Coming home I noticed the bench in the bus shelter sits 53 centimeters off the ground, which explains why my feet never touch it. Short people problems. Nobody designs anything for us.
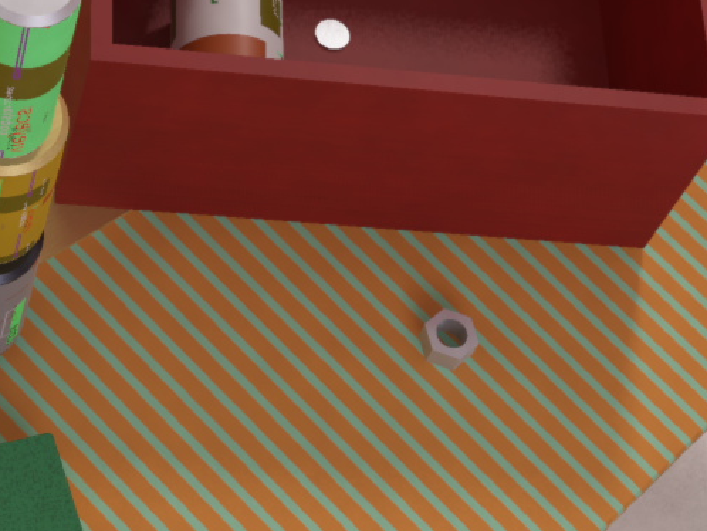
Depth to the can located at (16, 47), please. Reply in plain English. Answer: Depth: 115 centimeters.
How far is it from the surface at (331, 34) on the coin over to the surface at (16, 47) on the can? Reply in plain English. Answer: Close to 48 centimeters.
